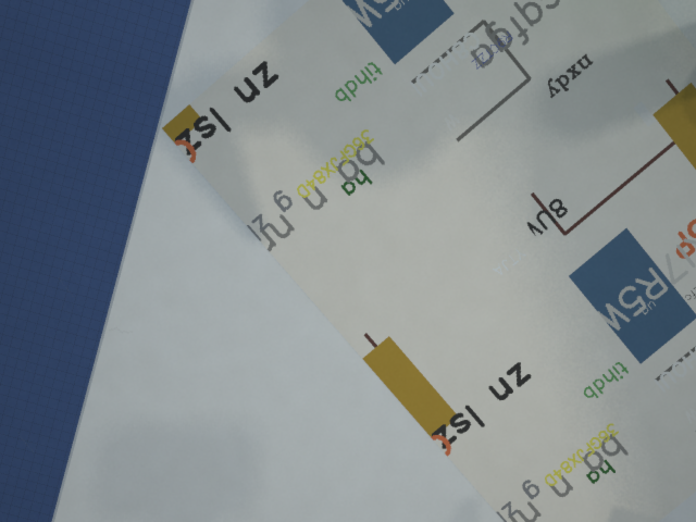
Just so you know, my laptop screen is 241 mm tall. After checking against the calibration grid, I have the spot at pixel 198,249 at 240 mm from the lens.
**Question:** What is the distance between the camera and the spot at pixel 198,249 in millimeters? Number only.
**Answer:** 240

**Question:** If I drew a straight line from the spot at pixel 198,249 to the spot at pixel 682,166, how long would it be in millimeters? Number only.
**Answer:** 203

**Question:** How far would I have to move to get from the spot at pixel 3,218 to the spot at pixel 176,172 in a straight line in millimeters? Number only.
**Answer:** 807

